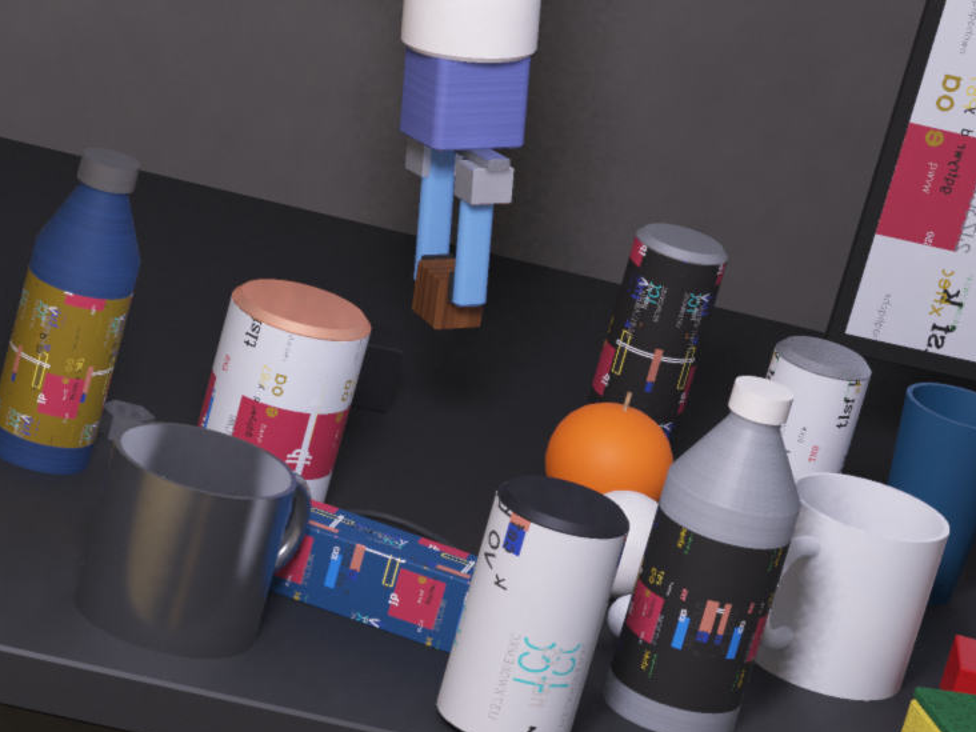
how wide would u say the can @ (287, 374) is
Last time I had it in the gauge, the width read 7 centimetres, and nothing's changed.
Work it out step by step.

True size = 7.0 cm (your figure)
So the width is 7.0 cm.
